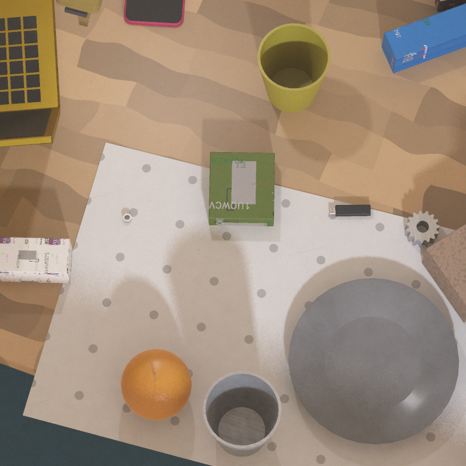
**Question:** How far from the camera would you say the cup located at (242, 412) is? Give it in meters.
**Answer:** around 2.19m

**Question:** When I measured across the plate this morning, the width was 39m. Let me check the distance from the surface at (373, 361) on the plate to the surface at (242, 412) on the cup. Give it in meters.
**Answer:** around 0.16m

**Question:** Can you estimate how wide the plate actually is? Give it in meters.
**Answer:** I think there's been a mix-up: it looks like 0.19m, not 39m.

